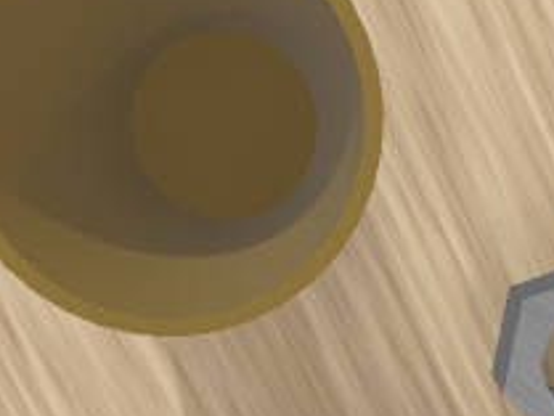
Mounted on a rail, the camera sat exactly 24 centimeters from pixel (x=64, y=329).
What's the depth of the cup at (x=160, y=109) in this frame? 23 centimeters.
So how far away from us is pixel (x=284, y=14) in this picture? 19 centimeters.
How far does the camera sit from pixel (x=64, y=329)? 24 centimeters.
